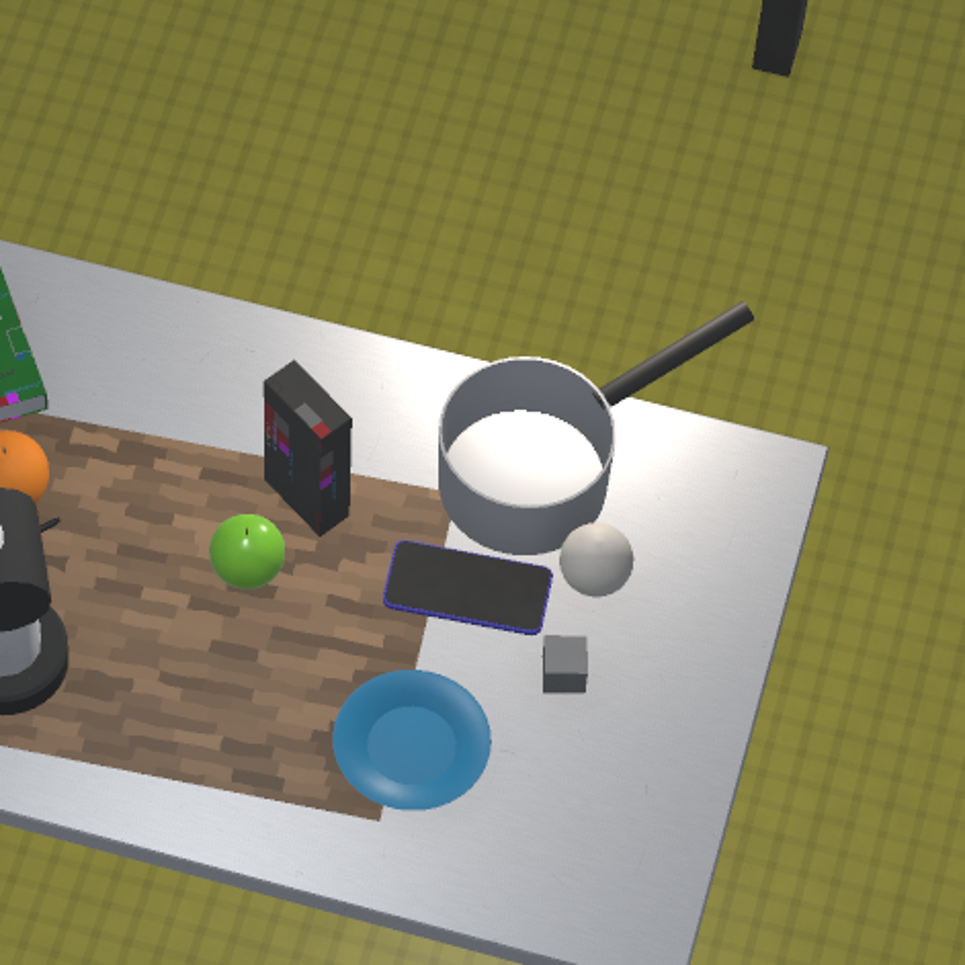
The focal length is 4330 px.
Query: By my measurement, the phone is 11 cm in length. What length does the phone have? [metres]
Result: You said it's 0.11 meters.
